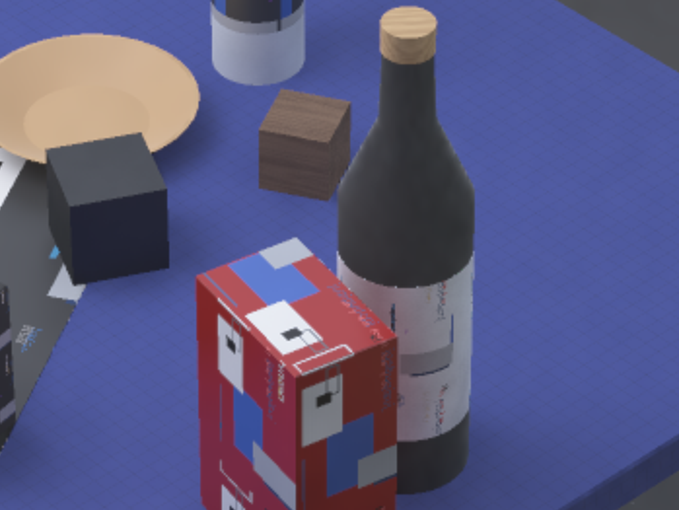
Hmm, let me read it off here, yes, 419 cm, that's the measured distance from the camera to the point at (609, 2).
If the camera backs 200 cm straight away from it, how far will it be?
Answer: 619 cm.
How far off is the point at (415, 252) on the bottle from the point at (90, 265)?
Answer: Roughly 32 cm.
